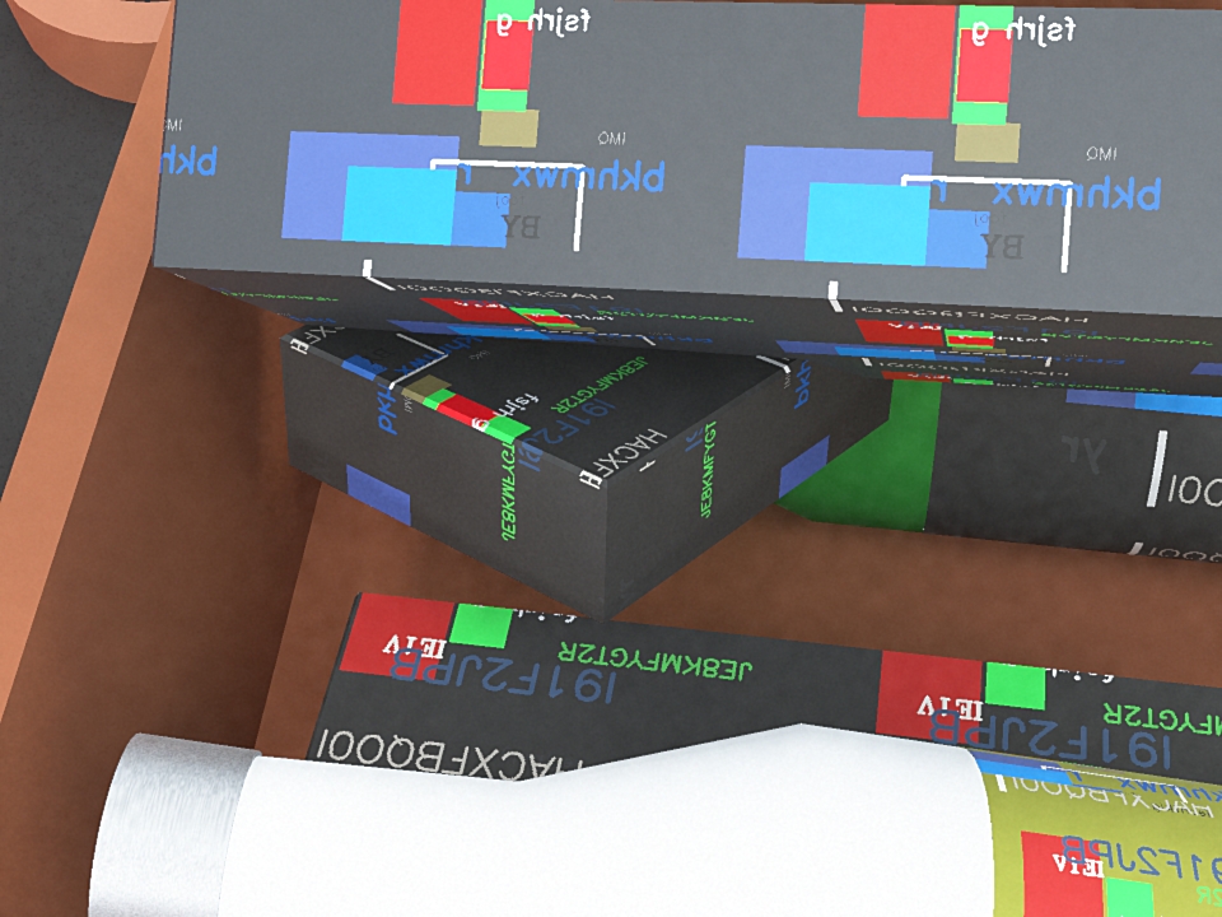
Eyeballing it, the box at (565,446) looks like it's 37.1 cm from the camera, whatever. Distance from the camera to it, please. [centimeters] 29.1 cm
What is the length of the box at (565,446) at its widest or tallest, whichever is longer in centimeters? 8.6 cm
